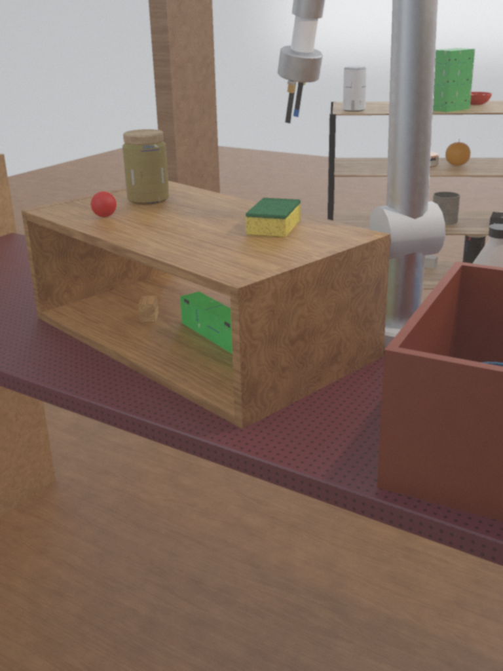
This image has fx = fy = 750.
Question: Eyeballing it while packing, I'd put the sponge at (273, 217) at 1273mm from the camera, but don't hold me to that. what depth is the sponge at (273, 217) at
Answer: 1045mm

